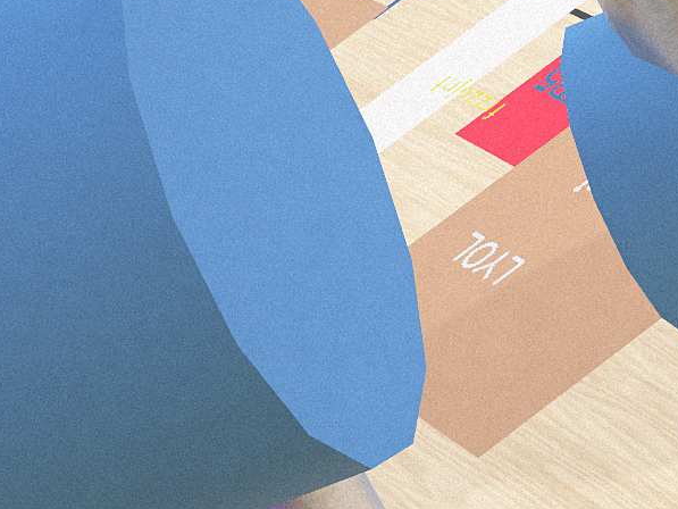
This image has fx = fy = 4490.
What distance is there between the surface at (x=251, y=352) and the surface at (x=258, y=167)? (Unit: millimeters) ~42 millimeters
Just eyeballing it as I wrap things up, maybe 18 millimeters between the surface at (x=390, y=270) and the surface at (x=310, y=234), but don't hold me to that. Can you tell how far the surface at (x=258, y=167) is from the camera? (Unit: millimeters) ~708 millimeters
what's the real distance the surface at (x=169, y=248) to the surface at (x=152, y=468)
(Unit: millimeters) ~40 millimeters
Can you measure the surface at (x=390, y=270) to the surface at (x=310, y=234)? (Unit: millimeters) ~31 millimeters
